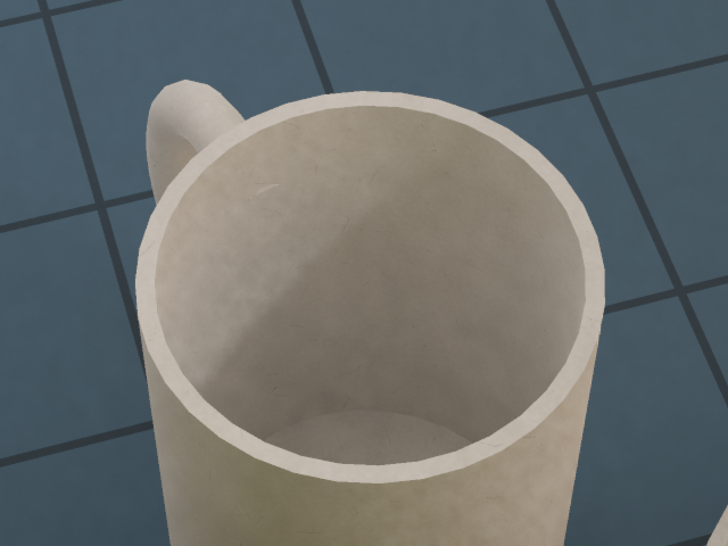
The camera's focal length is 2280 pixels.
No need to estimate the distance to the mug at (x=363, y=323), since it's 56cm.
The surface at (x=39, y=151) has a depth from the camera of 64.8cm.
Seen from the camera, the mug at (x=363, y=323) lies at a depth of 56cm.
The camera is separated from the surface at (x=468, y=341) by 55.3cm.
